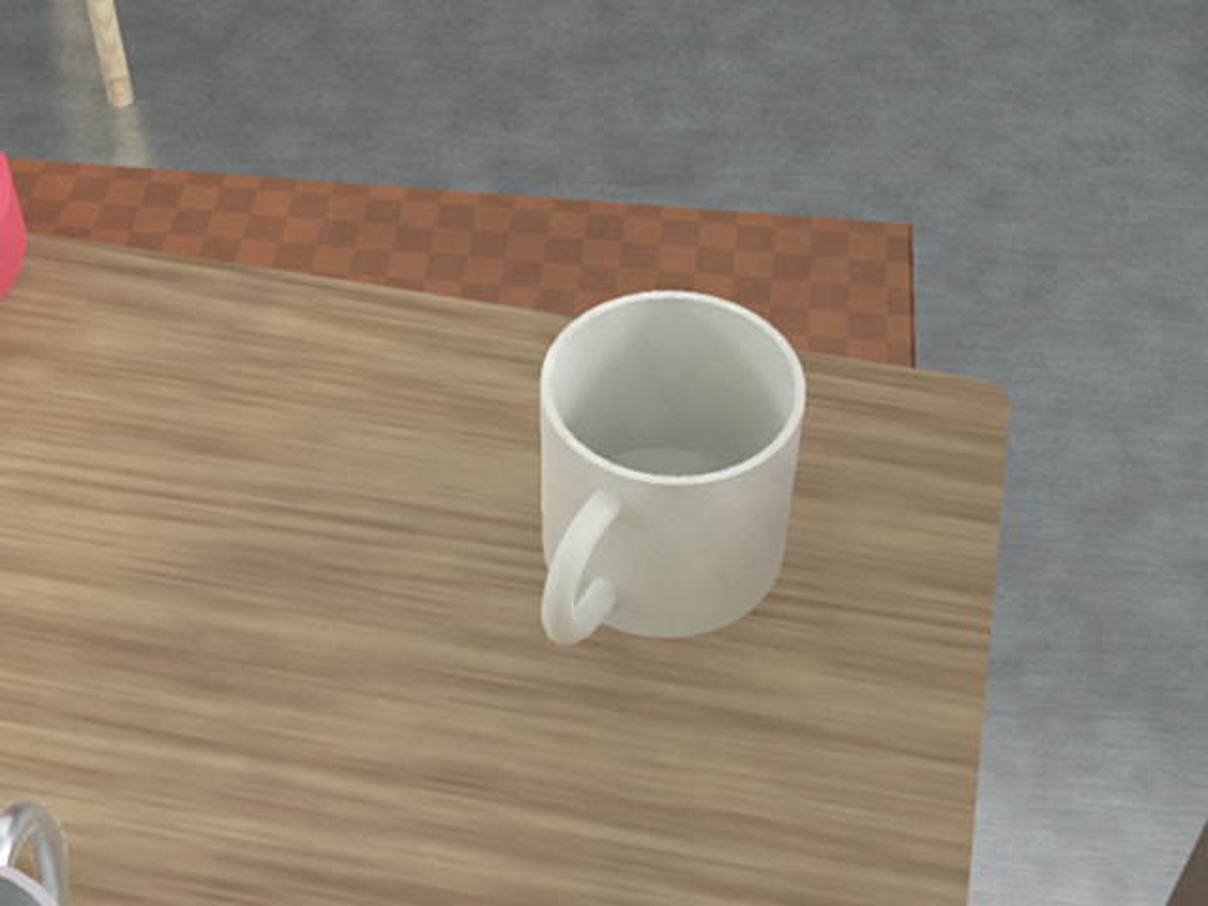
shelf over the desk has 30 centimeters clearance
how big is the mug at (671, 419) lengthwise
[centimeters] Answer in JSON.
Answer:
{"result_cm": 12}
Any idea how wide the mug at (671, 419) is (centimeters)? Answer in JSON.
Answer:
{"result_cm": 8}
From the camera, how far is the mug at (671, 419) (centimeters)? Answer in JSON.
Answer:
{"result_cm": 69}
